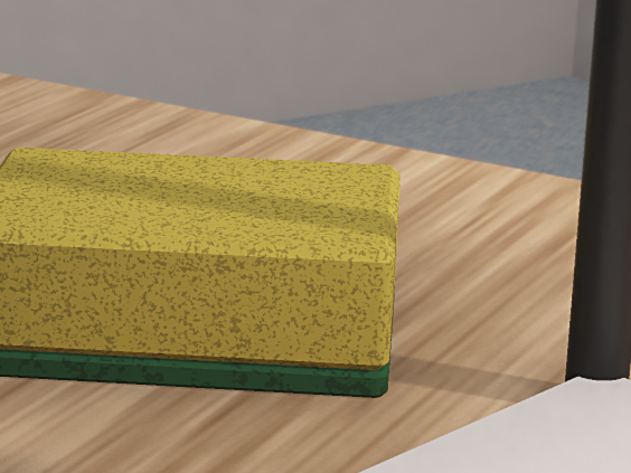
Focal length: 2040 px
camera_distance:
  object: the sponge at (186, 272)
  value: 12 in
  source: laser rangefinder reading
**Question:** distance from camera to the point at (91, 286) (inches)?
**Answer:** about 12.1 in

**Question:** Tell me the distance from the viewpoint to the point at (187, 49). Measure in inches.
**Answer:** about 98.5 in

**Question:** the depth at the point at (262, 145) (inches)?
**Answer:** about 16.8 in

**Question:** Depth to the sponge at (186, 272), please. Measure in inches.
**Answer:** 12 in

